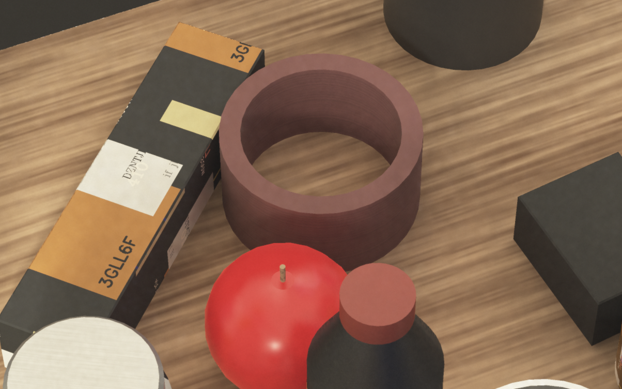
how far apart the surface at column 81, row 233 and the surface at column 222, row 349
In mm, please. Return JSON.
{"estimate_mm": 94}
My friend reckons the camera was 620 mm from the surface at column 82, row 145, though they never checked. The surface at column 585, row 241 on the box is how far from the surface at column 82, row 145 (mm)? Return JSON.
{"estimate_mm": 255}
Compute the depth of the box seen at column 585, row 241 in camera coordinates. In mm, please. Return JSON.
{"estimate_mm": 1114}
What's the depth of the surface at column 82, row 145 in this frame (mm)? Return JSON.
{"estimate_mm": 1193}
